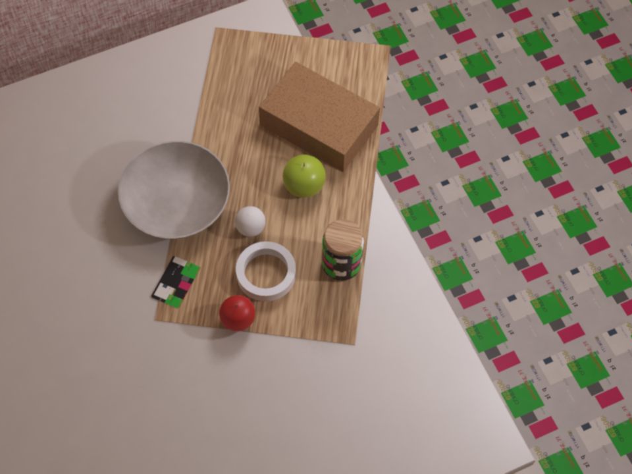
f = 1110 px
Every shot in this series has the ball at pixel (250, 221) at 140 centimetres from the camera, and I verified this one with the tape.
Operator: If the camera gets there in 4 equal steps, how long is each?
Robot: 35 centimetres
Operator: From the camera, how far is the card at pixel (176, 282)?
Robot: ~140 centimetres
